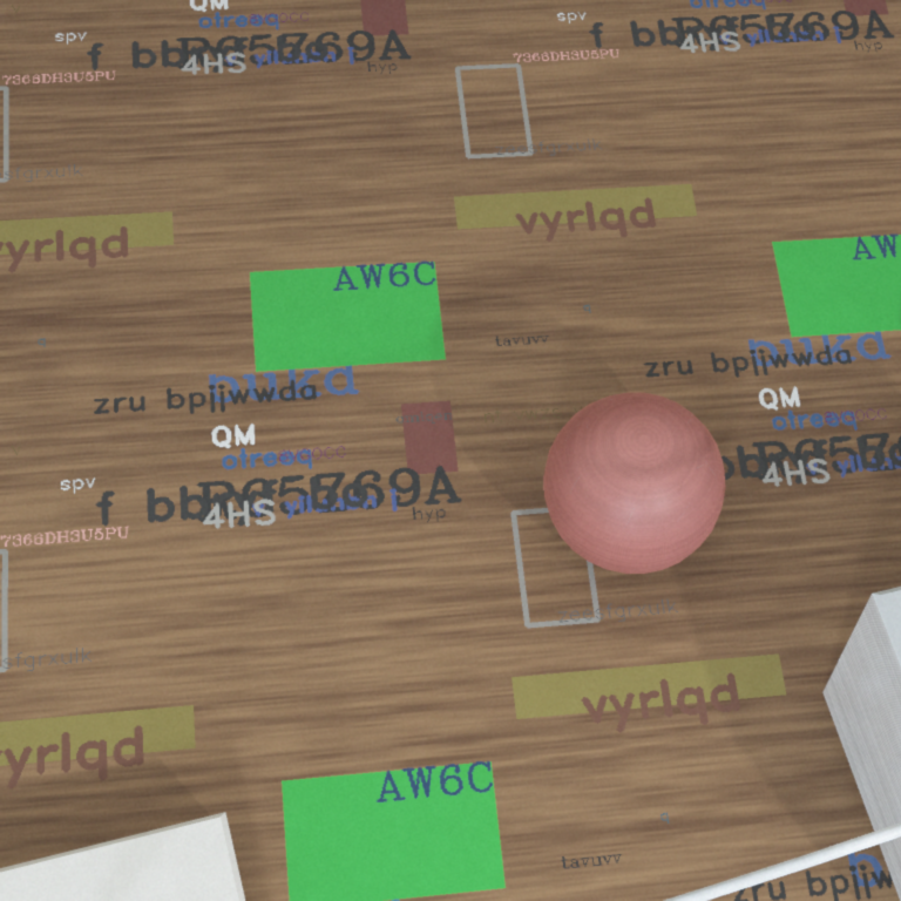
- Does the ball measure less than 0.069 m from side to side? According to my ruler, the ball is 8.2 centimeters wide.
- no
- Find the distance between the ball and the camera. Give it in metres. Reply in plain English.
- The camera is 0.916 m from the ball.
